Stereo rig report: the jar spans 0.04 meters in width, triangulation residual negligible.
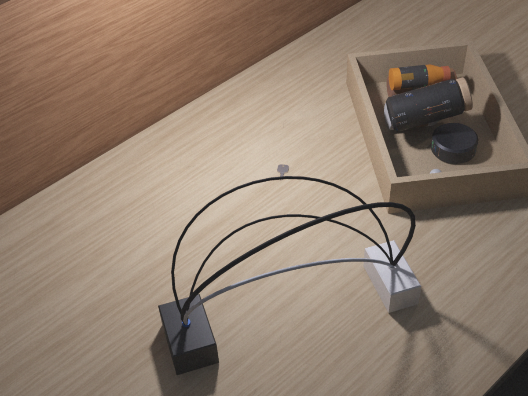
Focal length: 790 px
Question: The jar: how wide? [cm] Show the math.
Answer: Physical size ≈ 4.0 cm (as stated)
There's nothing to calculate: the width is 4.0 cm.
